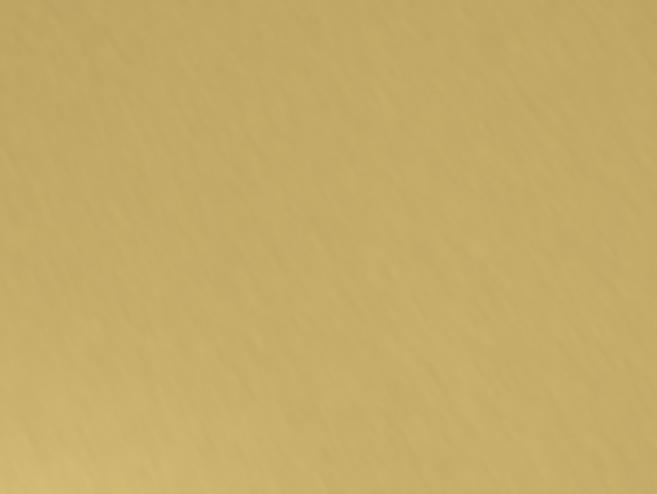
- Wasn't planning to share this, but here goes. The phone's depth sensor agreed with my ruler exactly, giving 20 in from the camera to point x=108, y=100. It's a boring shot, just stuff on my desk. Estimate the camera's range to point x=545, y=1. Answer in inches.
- 19.7 in
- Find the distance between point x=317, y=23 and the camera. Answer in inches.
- 20.1 in
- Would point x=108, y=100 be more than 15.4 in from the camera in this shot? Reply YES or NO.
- YES
